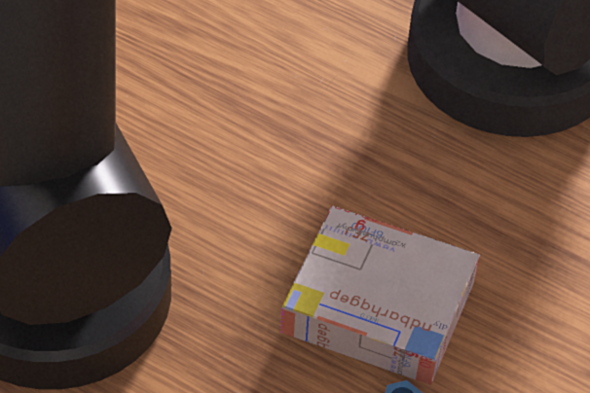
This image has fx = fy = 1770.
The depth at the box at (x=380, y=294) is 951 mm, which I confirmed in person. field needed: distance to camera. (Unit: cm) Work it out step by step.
Distance ~ 95.1 cm (from the question)
Answer: 95.1 cm
